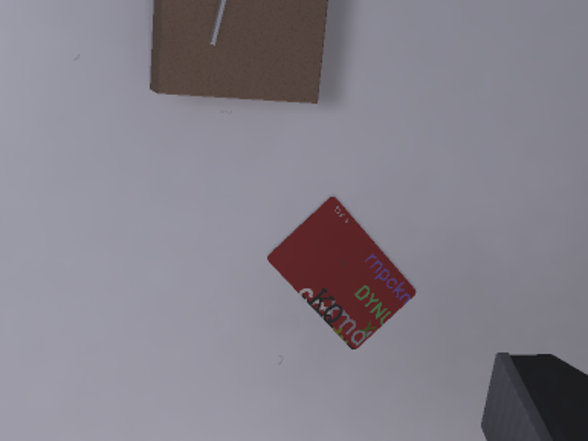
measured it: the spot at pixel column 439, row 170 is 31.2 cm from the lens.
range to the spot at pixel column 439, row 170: 31.2 cm
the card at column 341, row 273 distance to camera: 30.9 cm
